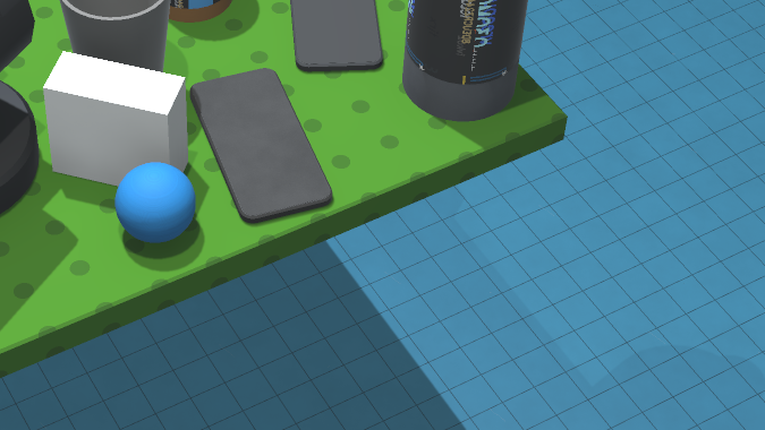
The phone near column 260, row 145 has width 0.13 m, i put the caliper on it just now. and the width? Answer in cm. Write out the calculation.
Actual size ≈ 13.0 cm (given)
So the width is 13.0 cm.
